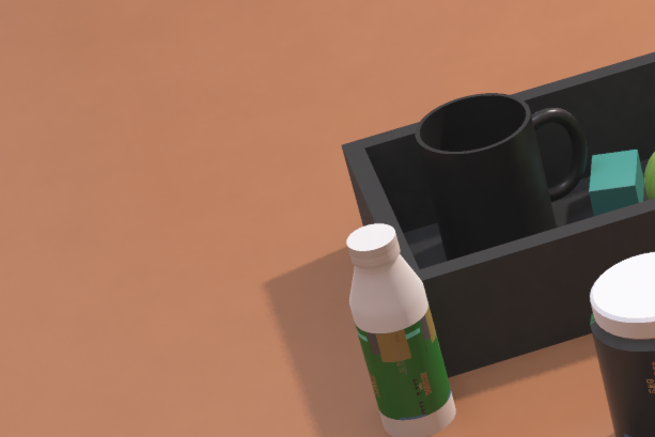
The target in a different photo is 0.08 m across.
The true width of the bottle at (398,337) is 0.04 m.
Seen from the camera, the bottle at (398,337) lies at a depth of 1.83 m.
